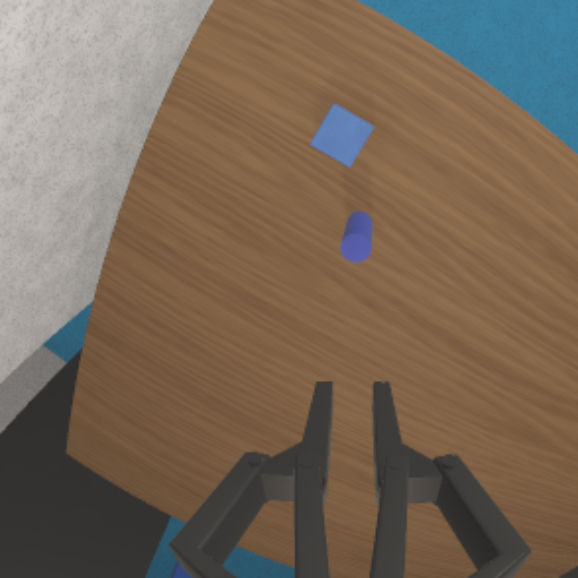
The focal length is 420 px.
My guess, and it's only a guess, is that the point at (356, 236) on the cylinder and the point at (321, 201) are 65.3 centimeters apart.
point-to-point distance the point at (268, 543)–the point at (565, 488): 61 centimeters.
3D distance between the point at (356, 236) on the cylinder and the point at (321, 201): 9.1 centimeters.
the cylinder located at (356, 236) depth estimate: 38.3 centimeters.
